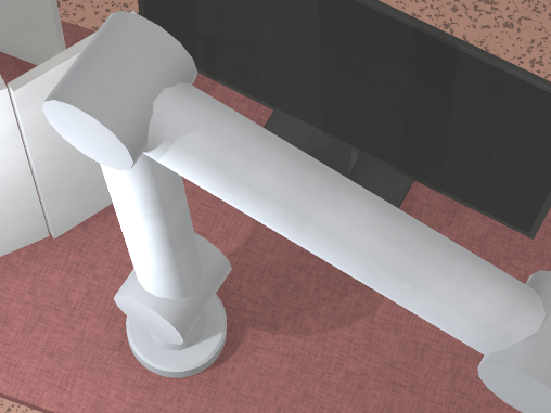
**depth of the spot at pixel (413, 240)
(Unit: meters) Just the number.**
1.32

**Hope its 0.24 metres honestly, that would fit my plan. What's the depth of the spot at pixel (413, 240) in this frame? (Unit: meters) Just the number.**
1.32

